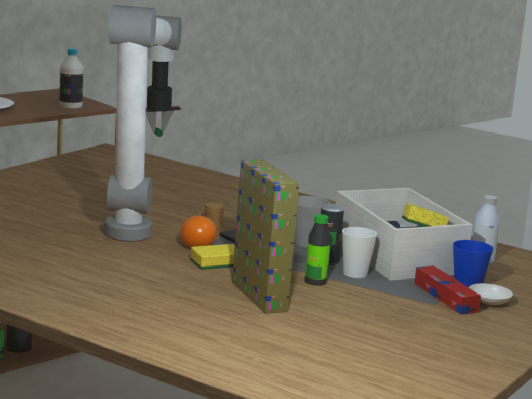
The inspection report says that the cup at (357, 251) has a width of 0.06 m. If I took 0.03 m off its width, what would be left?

0.03 m

